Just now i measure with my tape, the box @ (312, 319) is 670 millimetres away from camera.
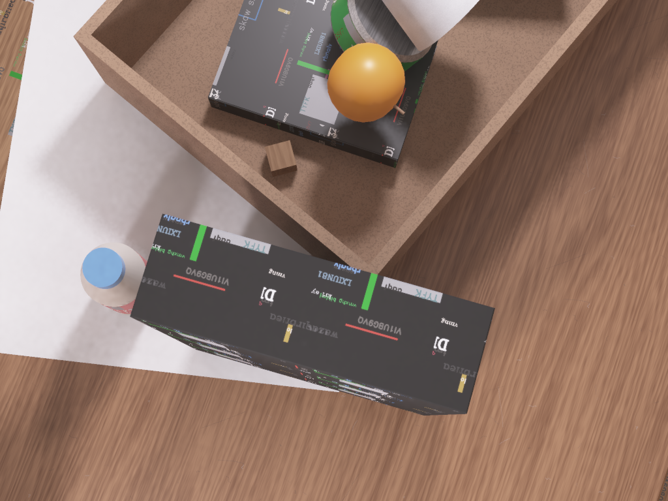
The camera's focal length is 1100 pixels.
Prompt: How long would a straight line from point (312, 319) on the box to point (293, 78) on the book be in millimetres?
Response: ~381 millimetres

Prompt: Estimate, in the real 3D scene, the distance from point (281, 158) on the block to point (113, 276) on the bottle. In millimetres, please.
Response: ~202 millimetres

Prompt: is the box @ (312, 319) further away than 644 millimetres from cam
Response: Yes

